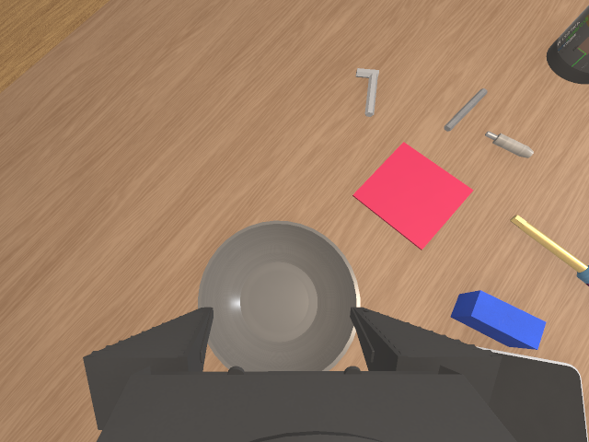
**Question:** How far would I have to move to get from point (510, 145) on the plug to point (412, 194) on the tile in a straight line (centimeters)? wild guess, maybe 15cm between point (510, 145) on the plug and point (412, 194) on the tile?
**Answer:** 11cm.

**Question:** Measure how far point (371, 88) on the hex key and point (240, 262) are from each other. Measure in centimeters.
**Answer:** 25cm.

